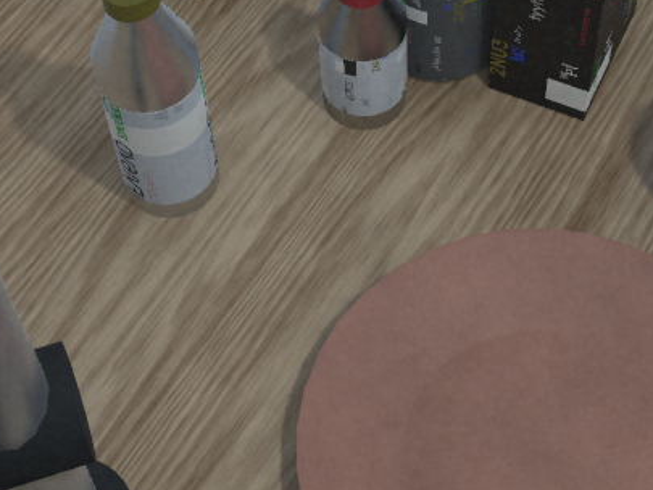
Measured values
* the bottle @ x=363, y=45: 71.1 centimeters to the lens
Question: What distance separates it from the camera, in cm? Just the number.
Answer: 71.1

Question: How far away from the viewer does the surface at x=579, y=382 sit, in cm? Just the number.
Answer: 68.7

